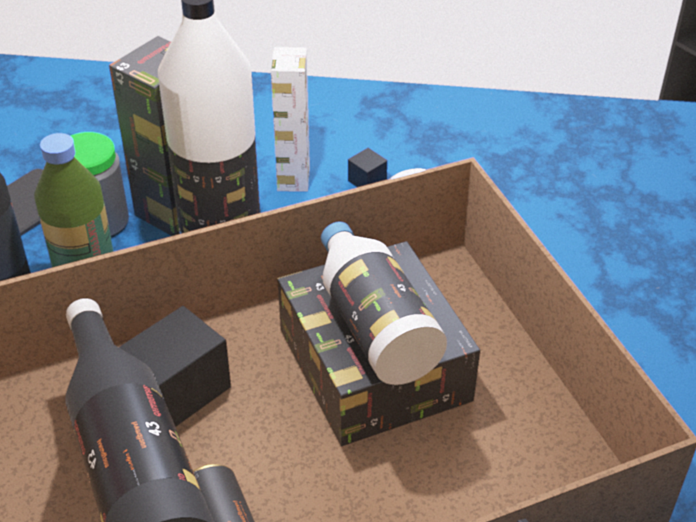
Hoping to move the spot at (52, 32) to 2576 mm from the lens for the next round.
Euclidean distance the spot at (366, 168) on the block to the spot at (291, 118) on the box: 110 mm.
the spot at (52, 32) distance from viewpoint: 3096 mm.
